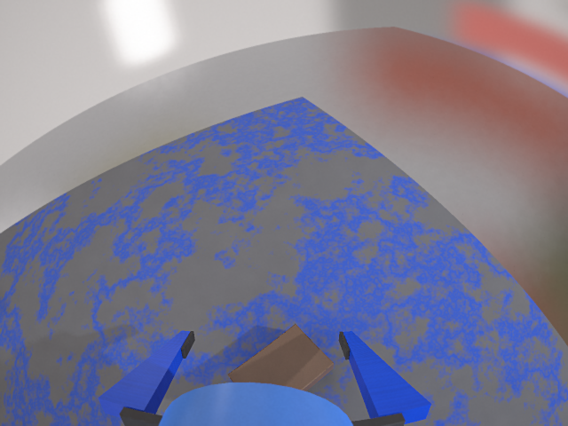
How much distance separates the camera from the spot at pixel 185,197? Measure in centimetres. 33.5
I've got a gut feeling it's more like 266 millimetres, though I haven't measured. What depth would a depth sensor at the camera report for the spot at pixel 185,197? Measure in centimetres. 33.5
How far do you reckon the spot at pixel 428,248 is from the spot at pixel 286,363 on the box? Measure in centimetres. 16.8
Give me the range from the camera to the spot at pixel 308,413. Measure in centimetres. 6.5
